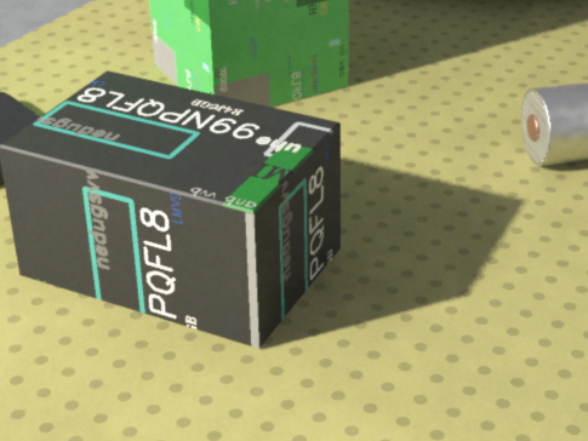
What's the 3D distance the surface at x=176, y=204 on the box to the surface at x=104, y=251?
1.6 in

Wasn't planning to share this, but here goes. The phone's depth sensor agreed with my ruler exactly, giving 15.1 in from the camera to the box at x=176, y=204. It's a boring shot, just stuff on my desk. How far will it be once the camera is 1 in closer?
14.1 in

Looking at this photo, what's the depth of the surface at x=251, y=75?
20.9 in

